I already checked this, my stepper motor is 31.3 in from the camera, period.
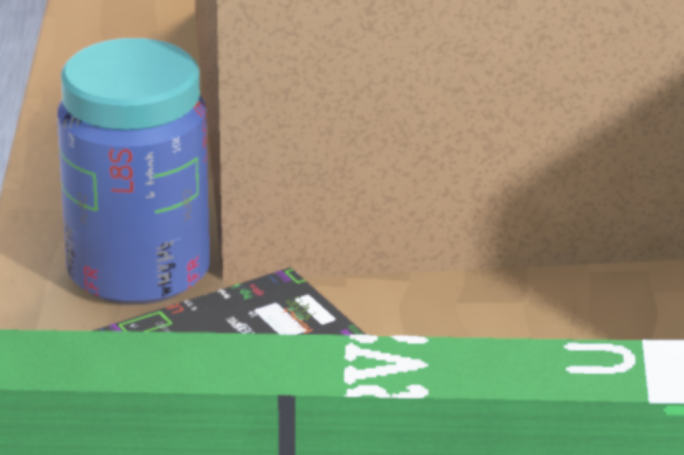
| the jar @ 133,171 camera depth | 46.9 in. |
